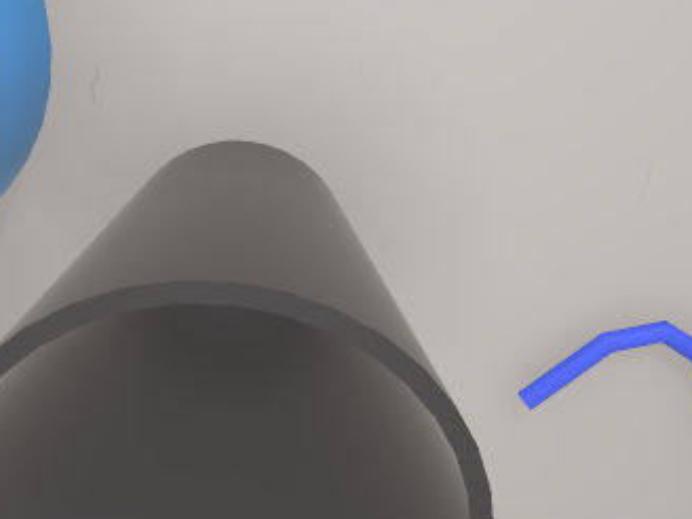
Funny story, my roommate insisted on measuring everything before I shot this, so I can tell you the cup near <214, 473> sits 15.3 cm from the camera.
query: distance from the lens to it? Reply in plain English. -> Seen from the camera, the cup near <214, 473> lies at a depth of 15.3 cm.
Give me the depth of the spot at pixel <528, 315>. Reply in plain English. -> Relative to the camera, the spot at pixel <528, 315> sits at a depth of 19.4 cm.
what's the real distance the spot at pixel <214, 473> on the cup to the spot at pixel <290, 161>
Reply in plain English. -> The distance from the spot at pixel <214, 473> on the cup to the spot at pixel <290, 161> is 5.6 cm.
